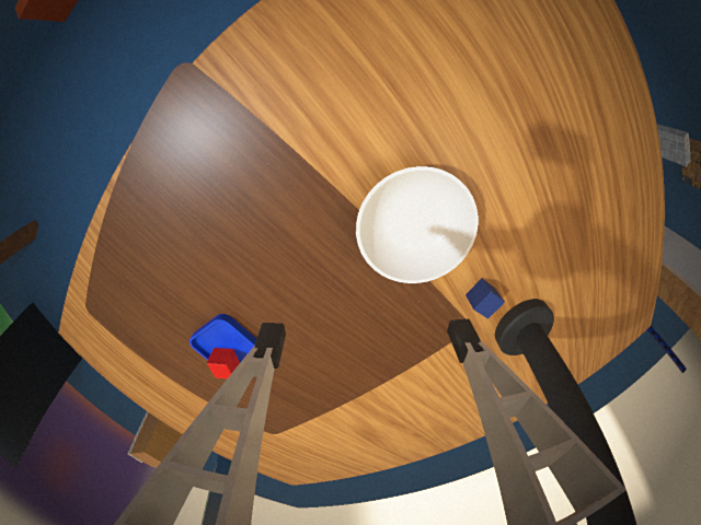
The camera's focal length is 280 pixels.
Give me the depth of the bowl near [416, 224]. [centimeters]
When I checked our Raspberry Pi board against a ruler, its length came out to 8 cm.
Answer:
25.6 cm.
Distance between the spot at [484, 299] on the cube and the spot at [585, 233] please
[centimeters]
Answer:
17.1 cm.
